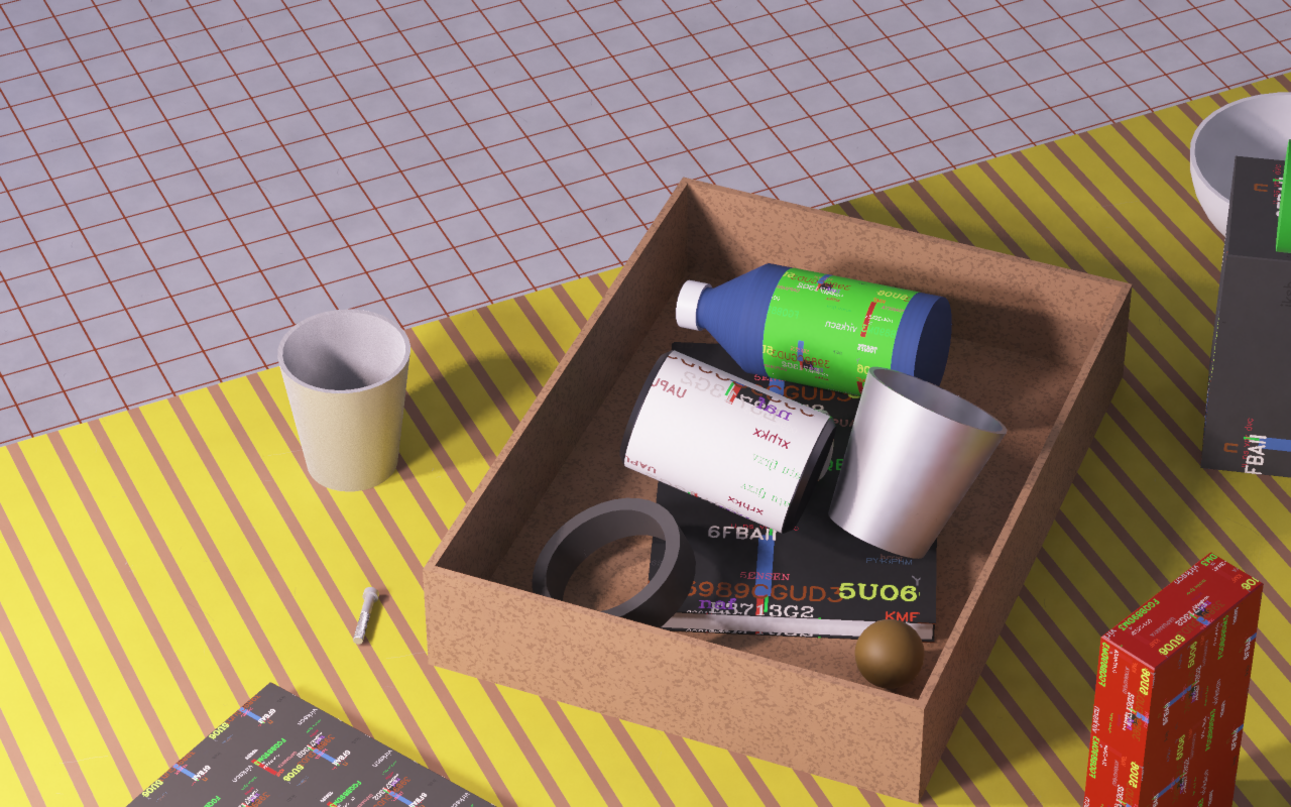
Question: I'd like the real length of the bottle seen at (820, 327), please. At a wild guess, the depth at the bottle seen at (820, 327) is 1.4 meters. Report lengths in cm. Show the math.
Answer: Depth ≈ 226.8 cm
Edges: (677, 303), (947, 355)
Size in the image = sqrt((947 - 677)^2 + (355 - 303)^2) = 275 px
Focal length ≈ 3660 px
True size = depth * size in the image / focal length = 226.8 * 275 / 3660 = 17.0 cm
